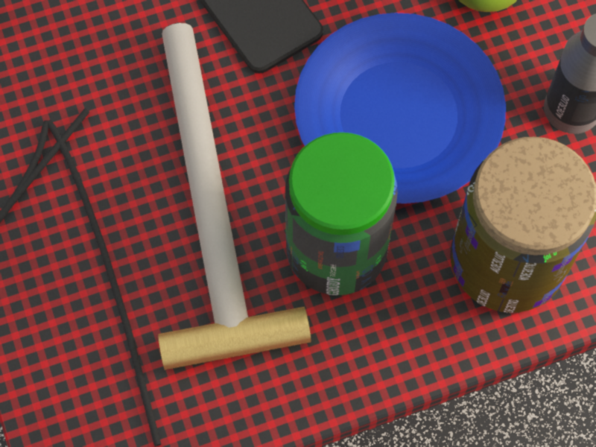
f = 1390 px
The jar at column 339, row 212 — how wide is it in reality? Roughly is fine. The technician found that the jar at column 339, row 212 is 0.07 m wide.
Based on your figure, 0.07 m.
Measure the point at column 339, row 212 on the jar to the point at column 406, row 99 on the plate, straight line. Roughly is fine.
Straight line: 0.2 m.
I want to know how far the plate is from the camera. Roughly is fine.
The camera is 1.04 m from the plate.
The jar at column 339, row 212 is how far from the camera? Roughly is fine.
The depth is 0.87 m.
